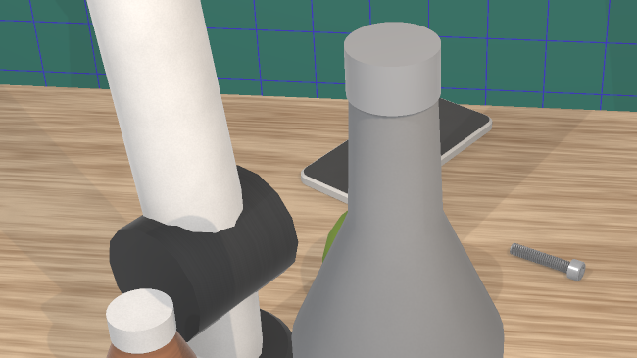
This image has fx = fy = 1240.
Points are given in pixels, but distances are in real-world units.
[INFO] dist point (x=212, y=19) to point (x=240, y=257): 60.4 cm
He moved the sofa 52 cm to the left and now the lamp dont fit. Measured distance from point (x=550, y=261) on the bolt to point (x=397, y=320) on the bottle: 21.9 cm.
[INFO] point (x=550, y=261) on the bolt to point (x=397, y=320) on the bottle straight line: 21.9 cm
